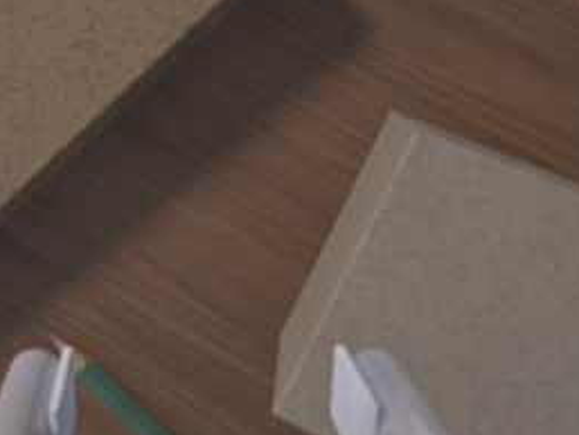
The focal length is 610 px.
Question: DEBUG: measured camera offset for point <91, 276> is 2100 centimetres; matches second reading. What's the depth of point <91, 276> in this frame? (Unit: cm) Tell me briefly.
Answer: Roughly 21.9 centimetres. The 2100 centimetres figure must have the wrong number or unit.

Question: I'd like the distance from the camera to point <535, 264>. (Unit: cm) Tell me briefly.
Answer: About 16.1 centimetres from the camera.

